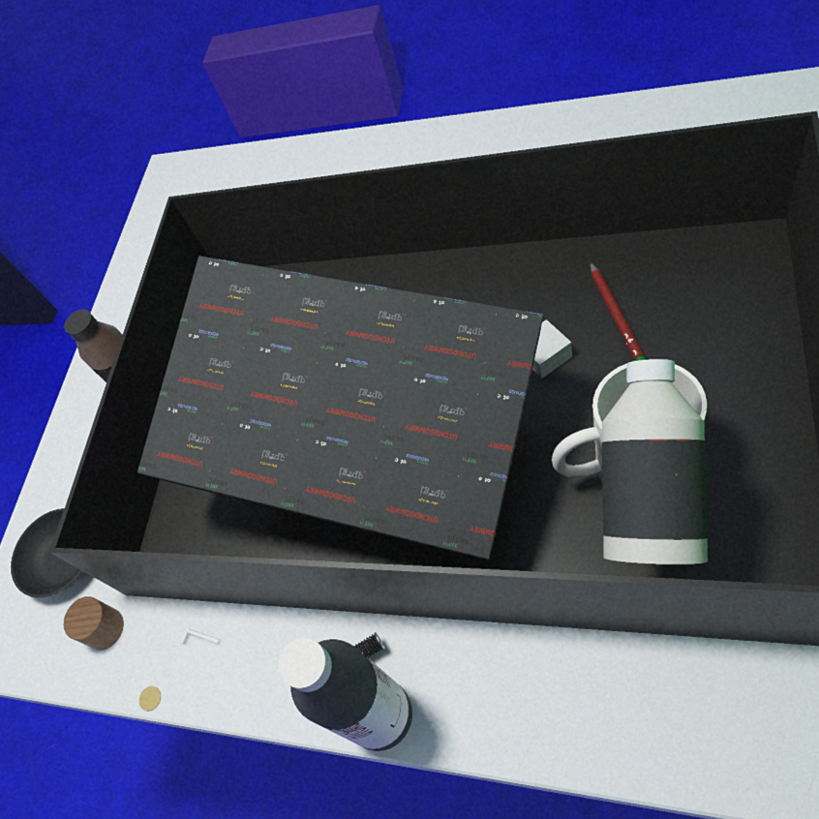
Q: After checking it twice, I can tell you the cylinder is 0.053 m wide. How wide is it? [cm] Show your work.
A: True size: about 5.3 cm (your figure)
There's nothing to calculate: the width is 5.3 cm.
